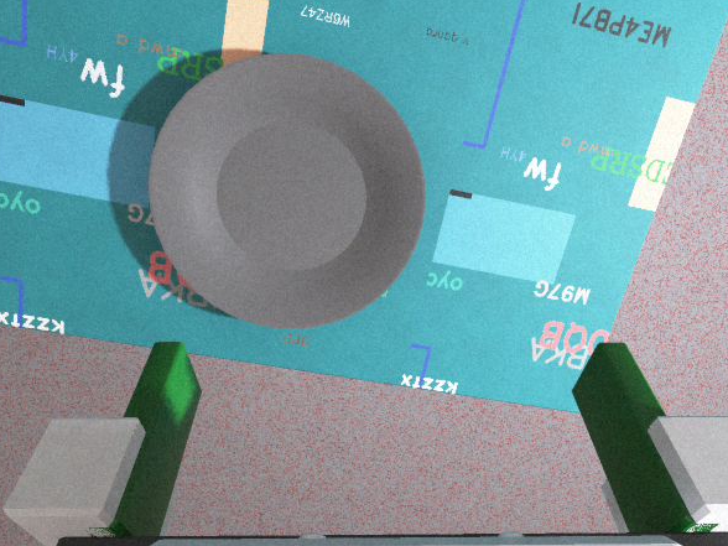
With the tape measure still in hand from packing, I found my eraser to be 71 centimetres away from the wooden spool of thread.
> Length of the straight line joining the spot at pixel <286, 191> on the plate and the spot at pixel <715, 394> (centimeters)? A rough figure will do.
Roughly 176 centimetres
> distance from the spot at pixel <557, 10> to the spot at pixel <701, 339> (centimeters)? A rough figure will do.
Roughly 152 centimetres
